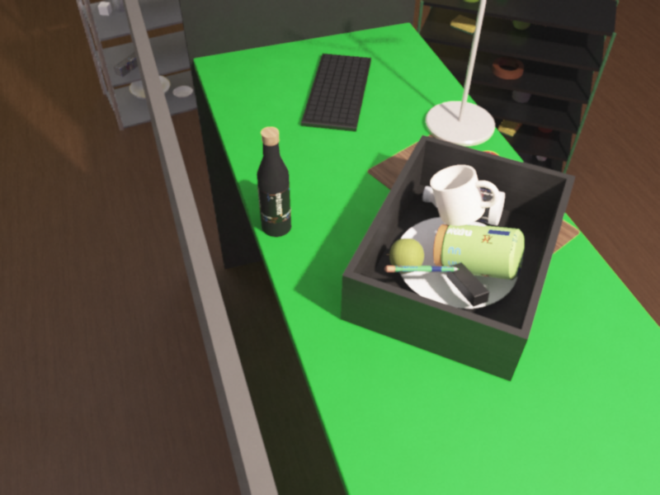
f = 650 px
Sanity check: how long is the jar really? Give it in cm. 15.2 centimetres
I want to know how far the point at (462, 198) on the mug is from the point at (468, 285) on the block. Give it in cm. 15 centimetres
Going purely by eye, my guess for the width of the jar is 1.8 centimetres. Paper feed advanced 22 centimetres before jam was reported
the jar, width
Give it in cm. 8.3 centimetres
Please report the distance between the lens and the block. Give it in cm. 109.1 centimetres
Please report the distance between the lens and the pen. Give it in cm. 107.7 centimetres
